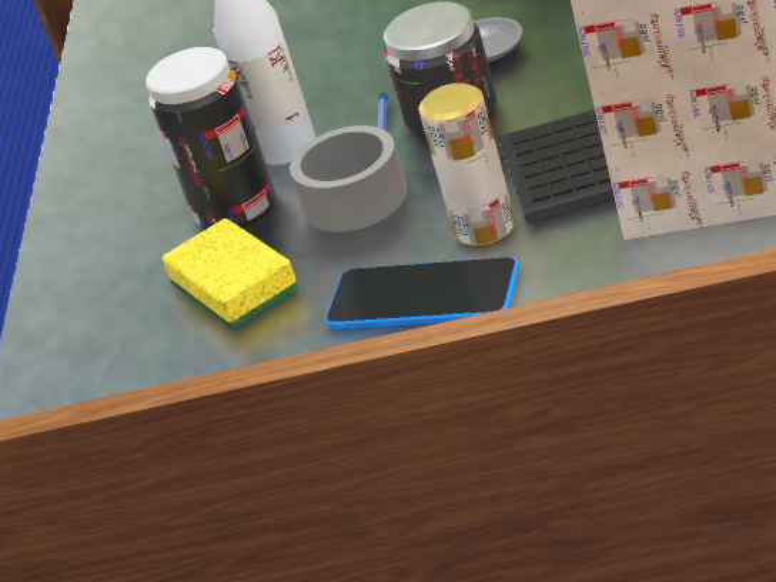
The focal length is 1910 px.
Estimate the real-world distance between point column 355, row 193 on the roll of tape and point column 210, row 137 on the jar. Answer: 14 centimeters
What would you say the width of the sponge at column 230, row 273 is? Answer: Maybe 8 centimeters.
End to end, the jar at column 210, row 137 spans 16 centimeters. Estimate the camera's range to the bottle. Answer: 170 centimeters from the camera.
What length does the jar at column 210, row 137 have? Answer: 16 centimeters end to end.
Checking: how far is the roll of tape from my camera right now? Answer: The camera is 162 centimeters from the roll of tape.
